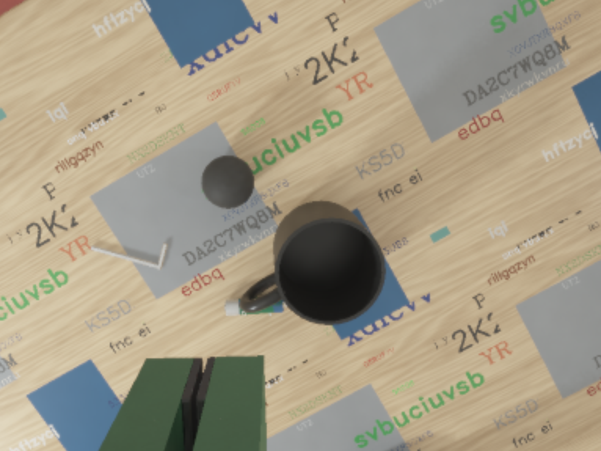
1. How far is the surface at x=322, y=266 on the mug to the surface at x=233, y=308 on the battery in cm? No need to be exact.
9 centimeters
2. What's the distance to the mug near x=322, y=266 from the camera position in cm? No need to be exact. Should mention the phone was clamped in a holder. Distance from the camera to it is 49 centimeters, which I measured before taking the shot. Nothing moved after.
49 centimeters
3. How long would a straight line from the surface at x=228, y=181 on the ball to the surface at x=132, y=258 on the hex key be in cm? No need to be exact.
12 centimeters
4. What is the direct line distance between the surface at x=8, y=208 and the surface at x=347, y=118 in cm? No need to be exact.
29 centimeters
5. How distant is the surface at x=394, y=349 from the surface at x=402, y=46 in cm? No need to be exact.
26 centimeters
